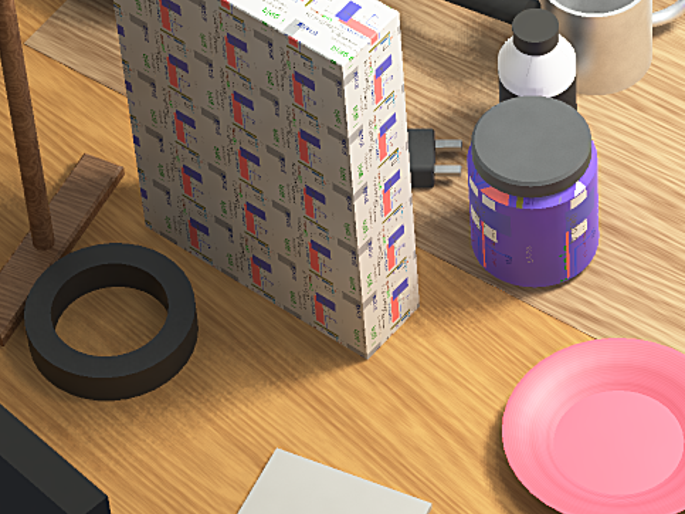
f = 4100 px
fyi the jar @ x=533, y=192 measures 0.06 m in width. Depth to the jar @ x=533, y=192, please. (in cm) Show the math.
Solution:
Physical size = 6.0 cm (from the question)
Edges: (470, 194), (597, 187)
Size in the image = √((597 - 470)² + (194 - 187)²) = 127 px
Depth = focal length · physical size / size in the image = 4100 · 6.0 / 127 = 193.7 cm
